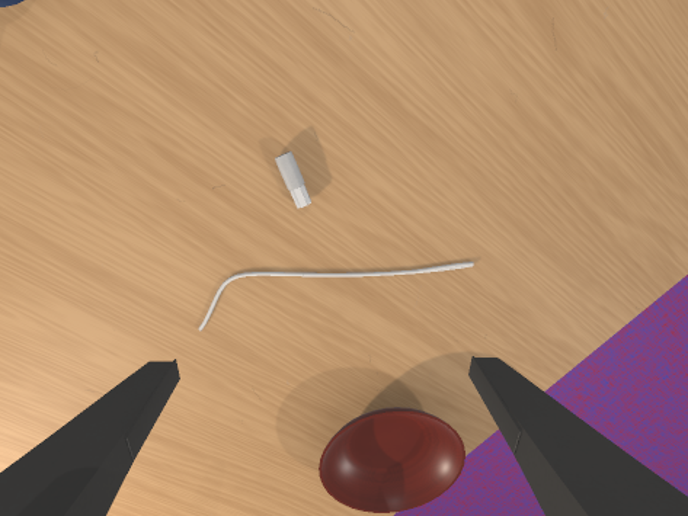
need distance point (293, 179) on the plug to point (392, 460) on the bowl approximately 13 inches
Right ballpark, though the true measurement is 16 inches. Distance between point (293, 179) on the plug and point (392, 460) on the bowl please 16 inches
